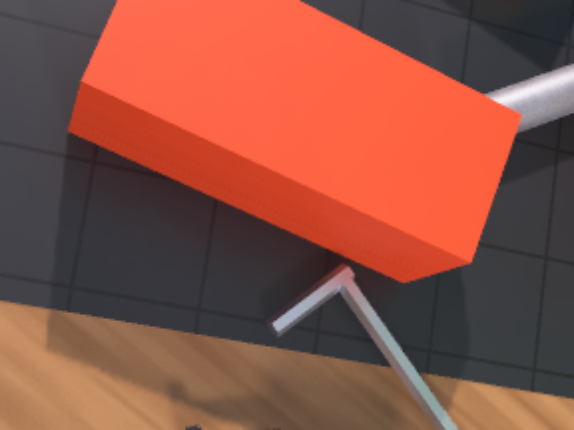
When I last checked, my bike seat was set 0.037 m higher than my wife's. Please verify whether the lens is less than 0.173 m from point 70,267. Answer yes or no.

No

